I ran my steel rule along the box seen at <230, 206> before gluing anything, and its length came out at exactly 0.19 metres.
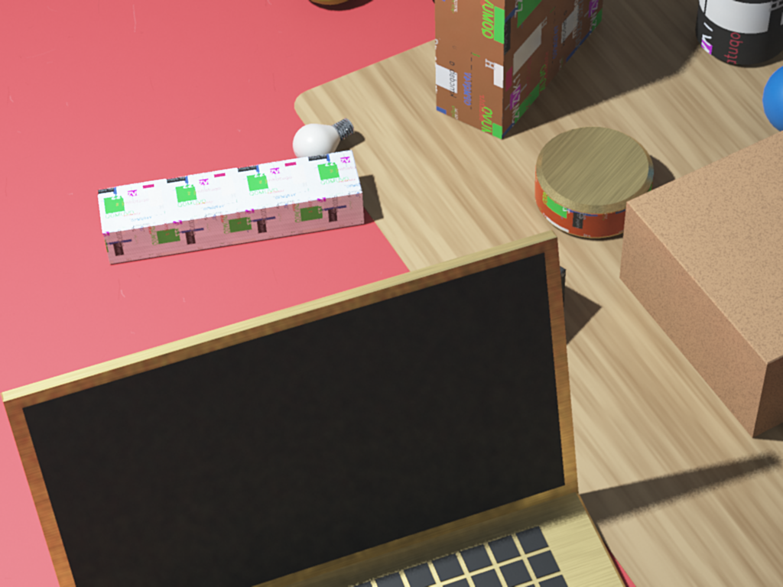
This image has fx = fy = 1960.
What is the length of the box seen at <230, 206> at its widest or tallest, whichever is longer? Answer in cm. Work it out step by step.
Real size ≈ 19.0 cm (your figure)
No estimate is needed, so the answer is 19.0 cm.
